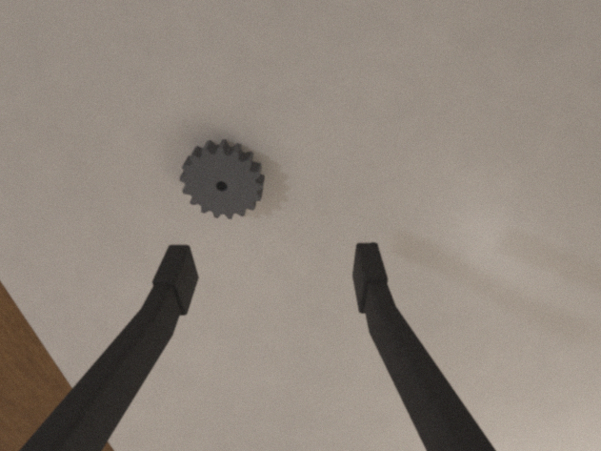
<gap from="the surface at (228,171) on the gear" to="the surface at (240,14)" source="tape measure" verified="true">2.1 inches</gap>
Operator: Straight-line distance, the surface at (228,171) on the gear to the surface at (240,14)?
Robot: 2.1 inches.
